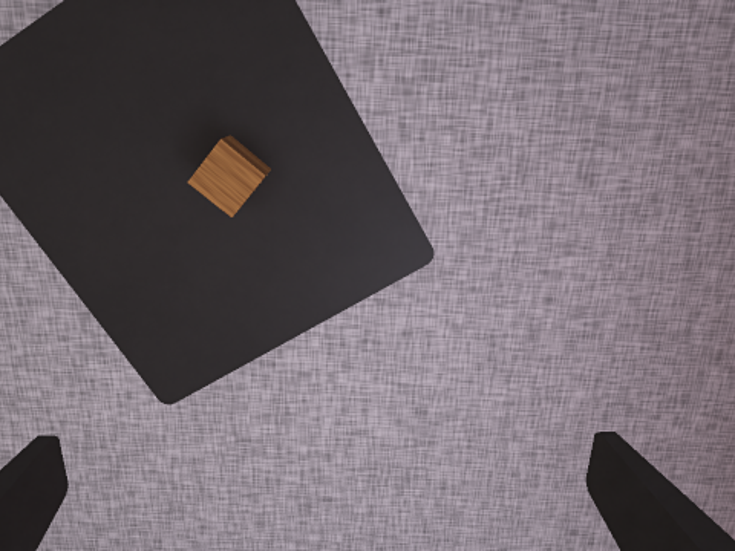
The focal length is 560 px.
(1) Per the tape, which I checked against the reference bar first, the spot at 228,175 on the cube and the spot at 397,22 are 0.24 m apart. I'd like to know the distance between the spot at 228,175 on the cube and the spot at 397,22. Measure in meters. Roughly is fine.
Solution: 0.24
